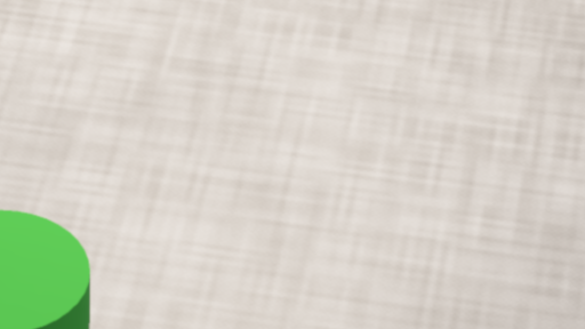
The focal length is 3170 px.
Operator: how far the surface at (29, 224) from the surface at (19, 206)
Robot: 23 centimeters
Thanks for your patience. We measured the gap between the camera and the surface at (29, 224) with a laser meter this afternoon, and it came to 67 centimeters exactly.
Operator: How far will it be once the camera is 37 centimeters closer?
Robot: 30 centimeters
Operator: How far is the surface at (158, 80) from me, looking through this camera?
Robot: 94.4 centimeters
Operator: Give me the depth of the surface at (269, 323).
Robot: 86.7 centimeters
